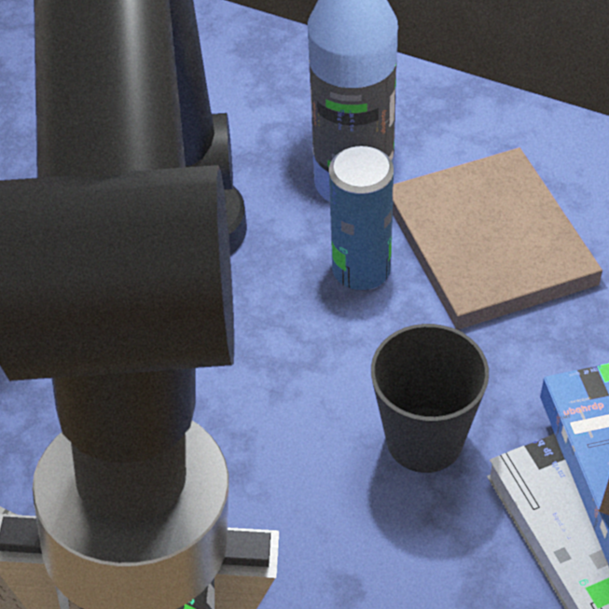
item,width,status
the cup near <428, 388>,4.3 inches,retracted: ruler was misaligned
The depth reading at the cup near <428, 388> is 39.8 inches.
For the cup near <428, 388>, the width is 3.4 inches.
